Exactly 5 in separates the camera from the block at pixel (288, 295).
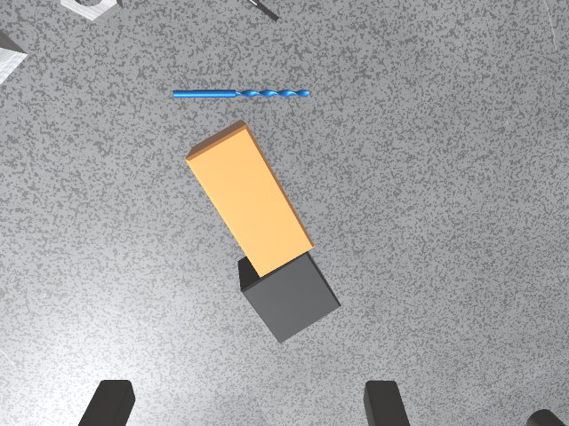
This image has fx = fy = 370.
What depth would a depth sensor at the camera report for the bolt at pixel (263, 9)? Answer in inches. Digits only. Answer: 5
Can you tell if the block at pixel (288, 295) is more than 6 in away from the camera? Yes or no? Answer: No.
